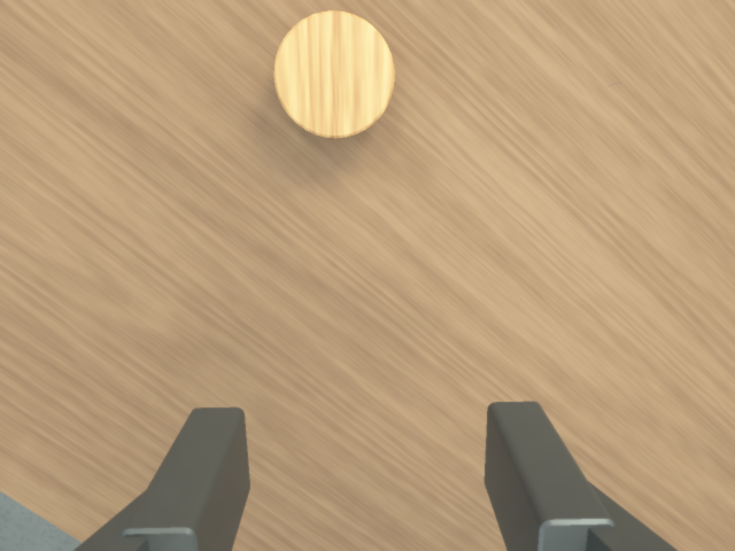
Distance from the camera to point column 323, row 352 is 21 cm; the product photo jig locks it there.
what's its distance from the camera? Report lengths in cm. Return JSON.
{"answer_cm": 21}
